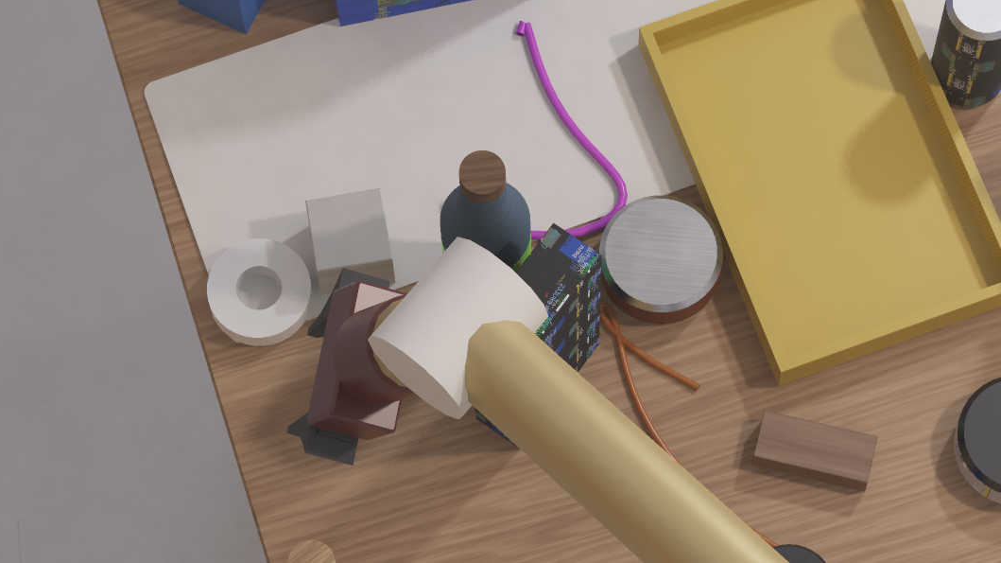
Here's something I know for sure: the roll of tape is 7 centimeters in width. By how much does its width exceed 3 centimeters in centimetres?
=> 4
